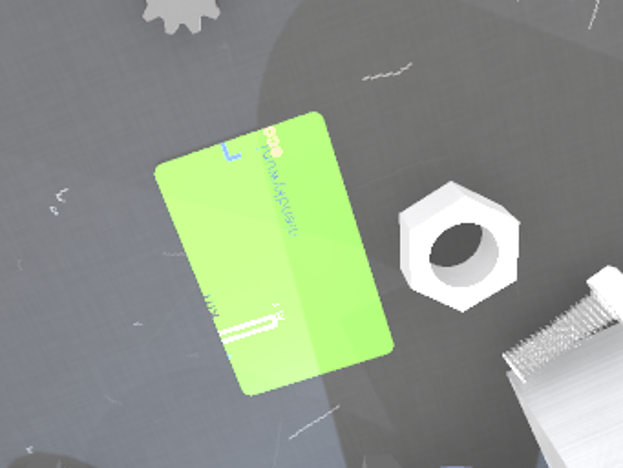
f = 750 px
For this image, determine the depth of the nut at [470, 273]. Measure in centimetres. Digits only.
23.7
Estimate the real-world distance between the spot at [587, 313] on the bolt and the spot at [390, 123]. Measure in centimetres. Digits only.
8.7
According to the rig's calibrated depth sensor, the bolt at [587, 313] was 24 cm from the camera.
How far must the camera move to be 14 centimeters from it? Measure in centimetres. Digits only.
10
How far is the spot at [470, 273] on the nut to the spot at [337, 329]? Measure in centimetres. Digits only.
4.7
